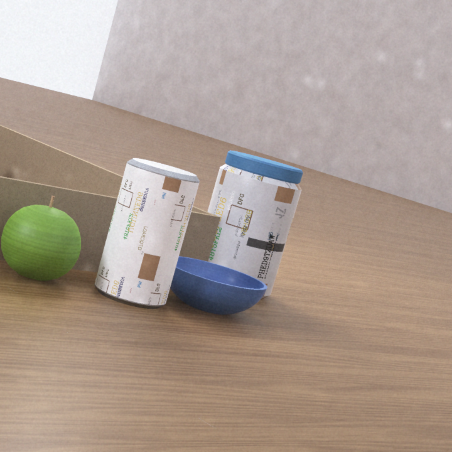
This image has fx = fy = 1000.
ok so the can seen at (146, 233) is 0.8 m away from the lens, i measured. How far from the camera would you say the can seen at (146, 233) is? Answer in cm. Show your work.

Depth ~ 80.0 cm (your figure)
No estimate is needed, so the answer is 80.0 cm.
